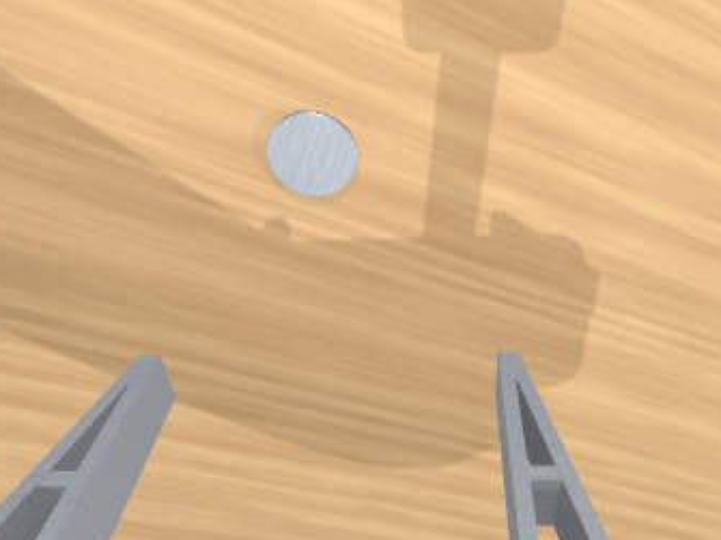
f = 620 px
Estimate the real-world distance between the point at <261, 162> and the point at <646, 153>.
It's about 4.5 inches.
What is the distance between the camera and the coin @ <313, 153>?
I'd say 7.3 inches.
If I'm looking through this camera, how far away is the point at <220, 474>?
Maybe 10.8 inches.
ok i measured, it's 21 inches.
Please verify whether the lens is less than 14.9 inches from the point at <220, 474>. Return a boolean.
False
